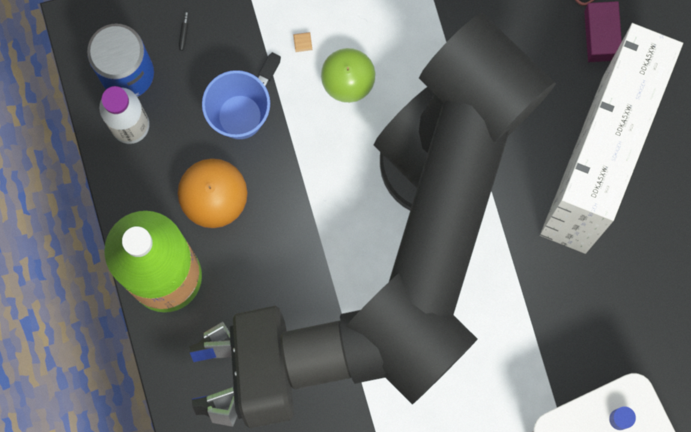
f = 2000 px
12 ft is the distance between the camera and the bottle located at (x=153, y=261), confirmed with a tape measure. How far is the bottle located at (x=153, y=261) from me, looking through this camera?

12 ft.

